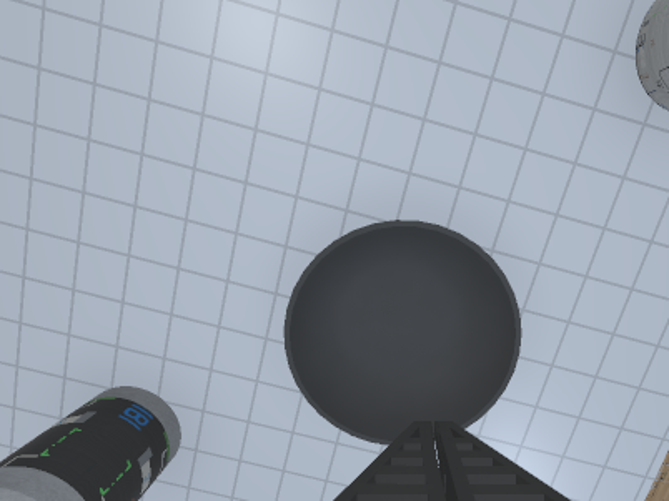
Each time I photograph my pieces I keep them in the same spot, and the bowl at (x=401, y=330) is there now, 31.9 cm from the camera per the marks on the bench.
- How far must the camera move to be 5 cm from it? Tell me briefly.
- That would be 26.9 cm.
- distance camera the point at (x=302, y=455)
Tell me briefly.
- It's 34.8 cm away.
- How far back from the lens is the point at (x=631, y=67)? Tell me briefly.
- The camera is 28.2 cm from the point at (x=631, y=67).
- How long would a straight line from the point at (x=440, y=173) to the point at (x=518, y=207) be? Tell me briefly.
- 6.1 cm
